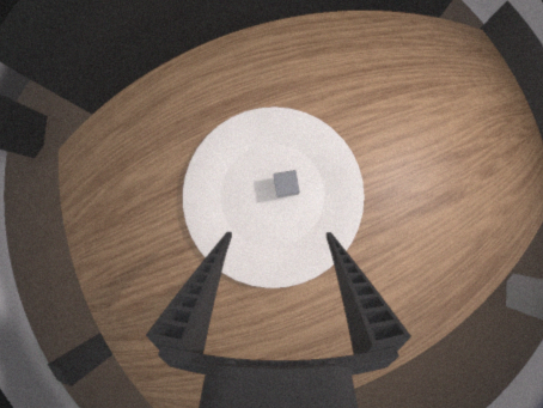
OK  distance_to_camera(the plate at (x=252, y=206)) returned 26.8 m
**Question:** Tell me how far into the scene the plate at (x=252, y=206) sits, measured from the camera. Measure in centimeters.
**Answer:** 26.8 m can't be right. It looks like about 26.8cm.

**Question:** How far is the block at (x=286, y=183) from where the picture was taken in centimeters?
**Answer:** 24cm

